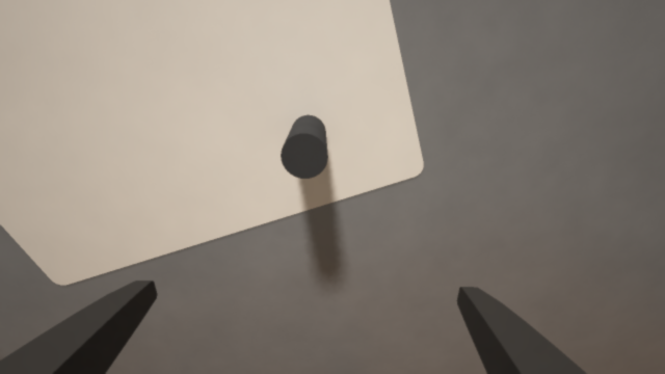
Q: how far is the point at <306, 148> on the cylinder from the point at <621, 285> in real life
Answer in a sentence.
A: Measured in 3D, the distance from the point at <306, 148> on the cylinder to the point at <621, 285> is 39 centimetres.
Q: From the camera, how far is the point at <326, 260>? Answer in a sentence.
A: The distance between the lens and the point at <326, 260> is 29 centimetres.
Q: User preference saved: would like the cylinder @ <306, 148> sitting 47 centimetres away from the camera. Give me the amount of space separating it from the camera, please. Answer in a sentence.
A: In camera coordinates, the cylinder @ <306, 148> has a depth of 17 centimetres.
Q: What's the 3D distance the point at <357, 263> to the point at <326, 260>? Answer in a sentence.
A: A string stretched from the point at <357, 263> to the point at <326, 260> would measure 3 centimetres.
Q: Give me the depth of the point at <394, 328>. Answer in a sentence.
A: The z-distance from the camera to the point at <394, 328> is 33 centimetres.
